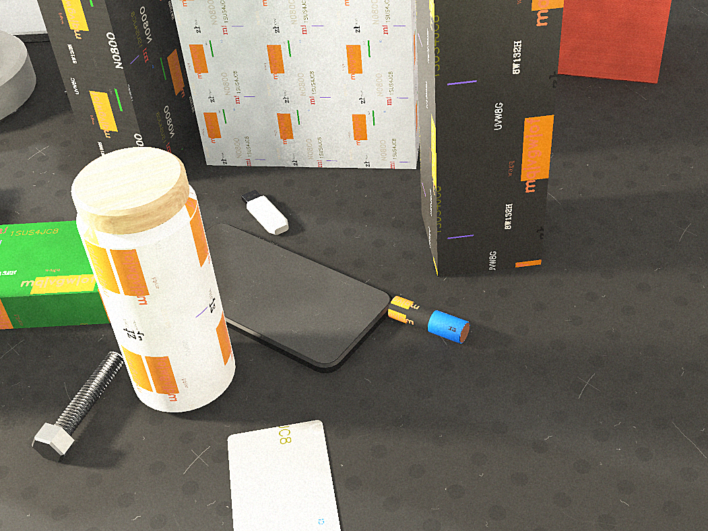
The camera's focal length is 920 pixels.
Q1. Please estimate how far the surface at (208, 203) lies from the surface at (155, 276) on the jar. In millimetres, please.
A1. About 230 mm.

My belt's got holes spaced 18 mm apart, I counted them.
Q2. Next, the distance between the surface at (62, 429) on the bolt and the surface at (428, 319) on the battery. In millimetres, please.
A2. About 220 mm.

